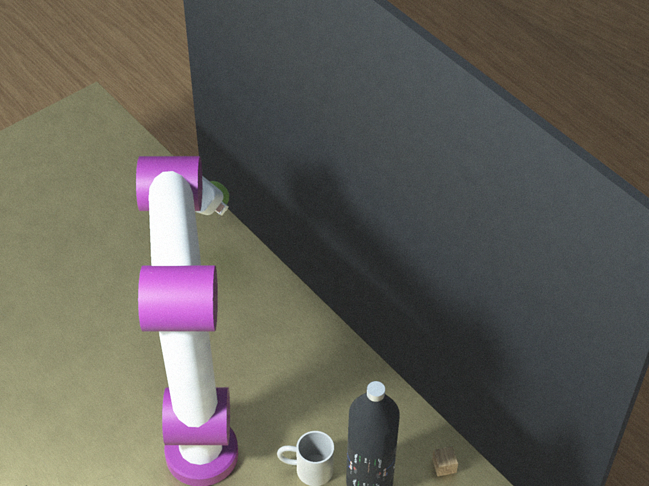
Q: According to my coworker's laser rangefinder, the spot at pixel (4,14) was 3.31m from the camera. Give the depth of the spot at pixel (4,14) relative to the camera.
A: 3.31m
